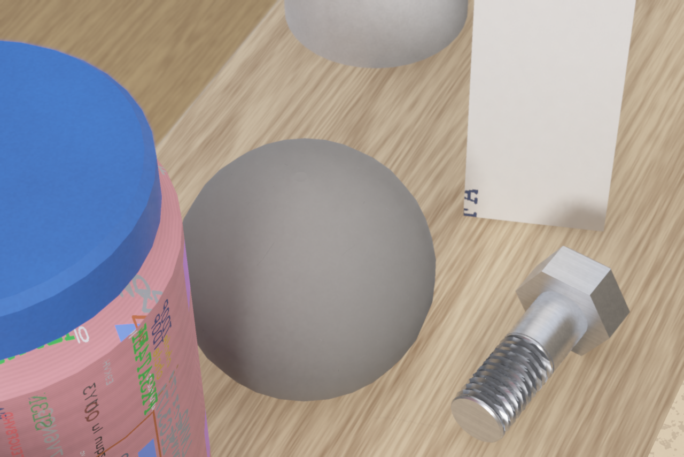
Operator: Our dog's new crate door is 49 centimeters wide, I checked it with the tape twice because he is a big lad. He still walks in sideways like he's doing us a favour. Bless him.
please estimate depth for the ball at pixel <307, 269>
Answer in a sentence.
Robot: In camera coordinates, the ball at pixel <307, 269> has a depth of 40.3 centimeters.
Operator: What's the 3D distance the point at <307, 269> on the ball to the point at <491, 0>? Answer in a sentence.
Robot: The straight-line distance between the point at <307, 269> on the ball and the point at <491, 0> is 8.8 centimeters.
